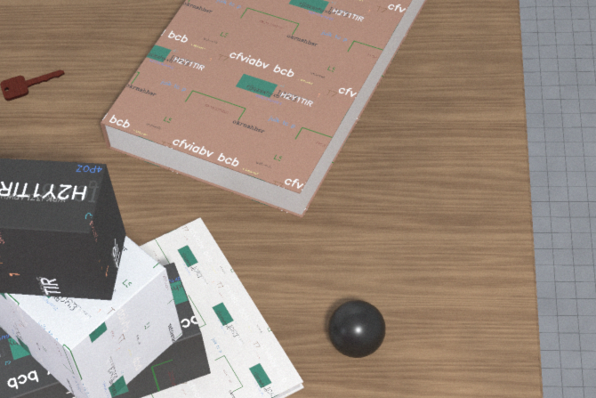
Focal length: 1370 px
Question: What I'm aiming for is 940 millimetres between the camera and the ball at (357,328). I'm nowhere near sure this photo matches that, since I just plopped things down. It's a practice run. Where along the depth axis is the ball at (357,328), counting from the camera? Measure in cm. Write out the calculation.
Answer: True span ~ 3.9 cm
Edges: (328, 328), (385, 328)
Span in the image = 385 - 328 = 57 px
Depth = focal length * true span / span in the image = 1370 * 3.9 / 57 = 93.7 cm
